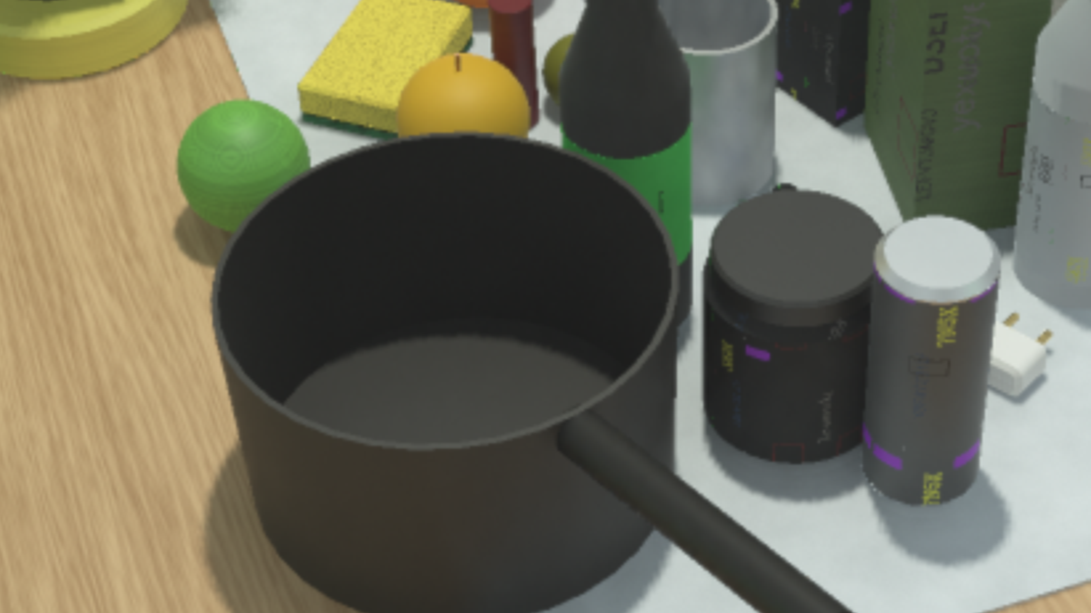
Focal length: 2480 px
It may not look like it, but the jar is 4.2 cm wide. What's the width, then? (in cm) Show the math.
Physical size ≈ 4.2 cm (as stated)
No estimate is needed, so the answer is 4.2 cm.
